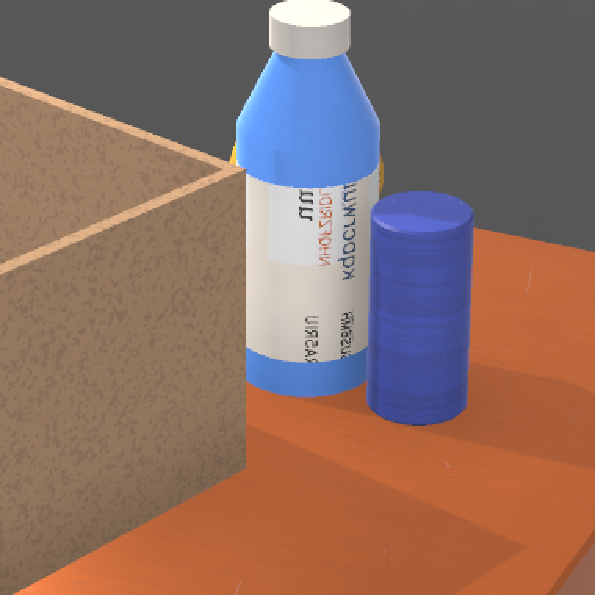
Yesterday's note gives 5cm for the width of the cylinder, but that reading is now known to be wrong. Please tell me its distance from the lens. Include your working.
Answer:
Real size ≈ 3.8 cm
Edge pixels: (368, 307), (470, 309)
Apparent size = √((470 - 368)² + (309 - 307)²) = 102 px
Focal length ≈ 2840 px
Depth = focal length · real size / apparent size = 2840 · 3.8 / 102 = 105.8 cm
